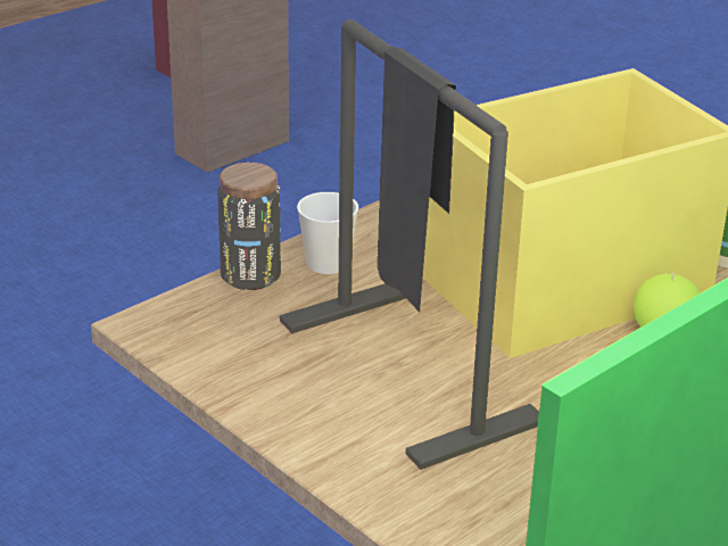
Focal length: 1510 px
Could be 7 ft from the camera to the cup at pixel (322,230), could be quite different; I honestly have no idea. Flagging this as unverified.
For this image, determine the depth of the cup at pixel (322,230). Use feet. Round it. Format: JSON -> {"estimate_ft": 6}
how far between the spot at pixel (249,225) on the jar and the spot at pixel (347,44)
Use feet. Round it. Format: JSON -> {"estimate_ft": 1}
